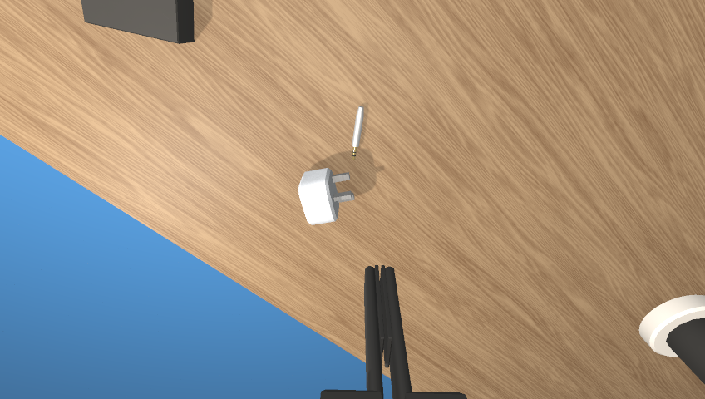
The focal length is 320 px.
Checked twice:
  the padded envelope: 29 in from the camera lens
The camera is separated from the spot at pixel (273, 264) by 14.6 in.
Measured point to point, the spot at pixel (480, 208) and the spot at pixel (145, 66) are 13.1 in apart.
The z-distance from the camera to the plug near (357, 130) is 11.3 in.
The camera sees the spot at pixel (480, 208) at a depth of 13 in.
